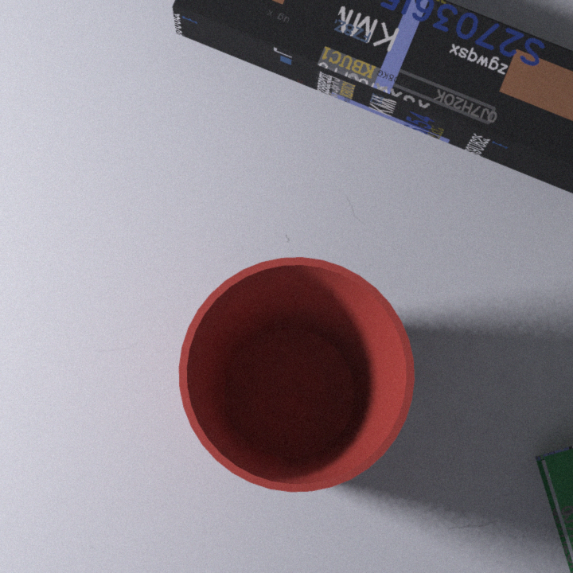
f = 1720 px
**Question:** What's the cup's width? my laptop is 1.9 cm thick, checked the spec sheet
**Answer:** Approx. 8.7 cm

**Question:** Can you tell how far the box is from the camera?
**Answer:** Approx. 71.2 cm

